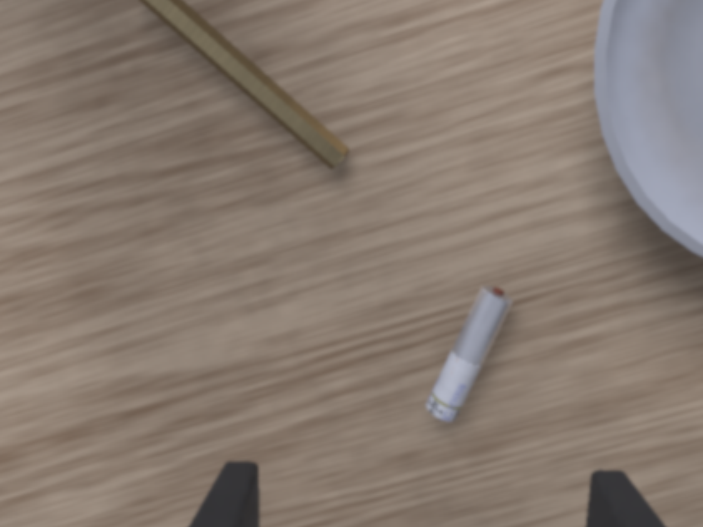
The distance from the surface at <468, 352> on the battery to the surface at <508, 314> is 19 mm.
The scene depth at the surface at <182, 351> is 223 mm.
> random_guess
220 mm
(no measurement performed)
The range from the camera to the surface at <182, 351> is 223 mm.
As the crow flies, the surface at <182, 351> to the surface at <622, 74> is 158 mm.
